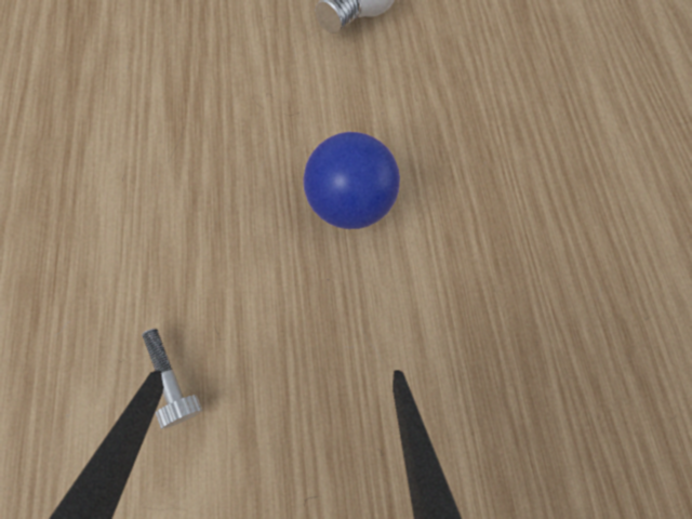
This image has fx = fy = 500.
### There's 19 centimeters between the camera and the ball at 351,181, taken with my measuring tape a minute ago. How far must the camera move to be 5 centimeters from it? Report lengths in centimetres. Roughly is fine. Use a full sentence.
It works out to 14 centimeters.

